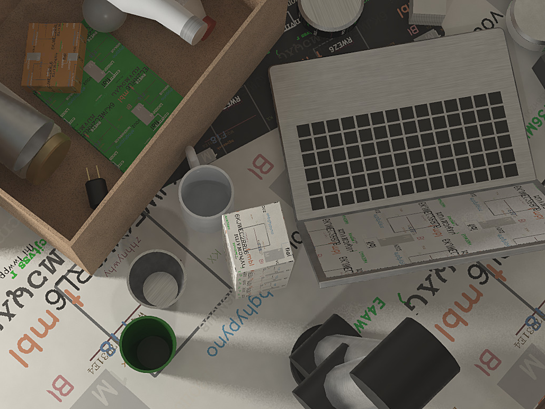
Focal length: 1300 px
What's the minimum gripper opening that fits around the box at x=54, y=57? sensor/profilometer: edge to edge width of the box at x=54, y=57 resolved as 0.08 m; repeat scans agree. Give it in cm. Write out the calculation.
Physical size = 8.0 cm (your figure)
Answer: 8.0 cm
